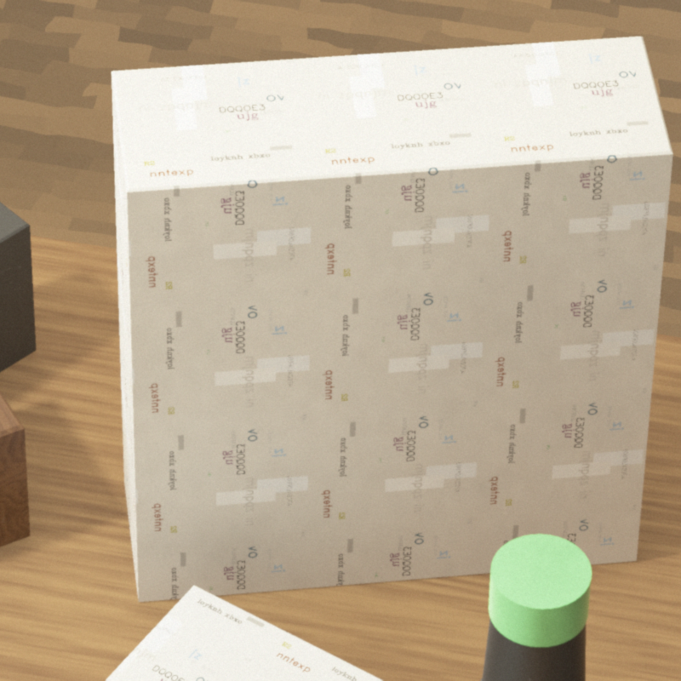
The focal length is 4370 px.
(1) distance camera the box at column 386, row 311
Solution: roughly 1.51 m
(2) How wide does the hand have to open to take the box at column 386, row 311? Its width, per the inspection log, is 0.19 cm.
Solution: 0.19 cm can't be right. It looks like about 0.19 m.
